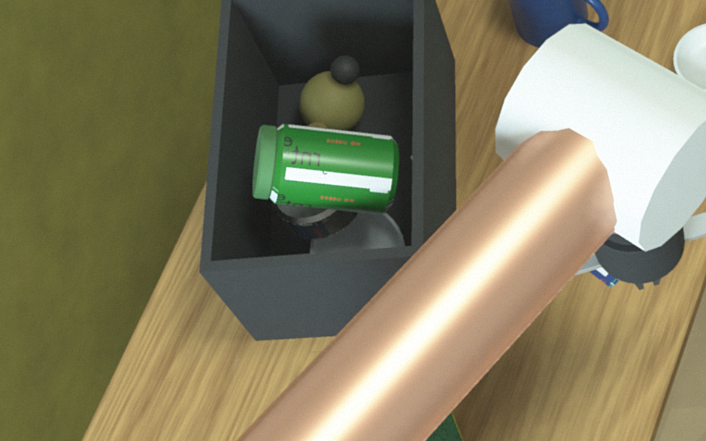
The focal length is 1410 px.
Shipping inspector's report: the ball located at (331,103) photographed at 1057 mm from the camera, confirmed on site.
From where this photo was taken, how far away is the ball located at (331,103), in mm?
1057 mm
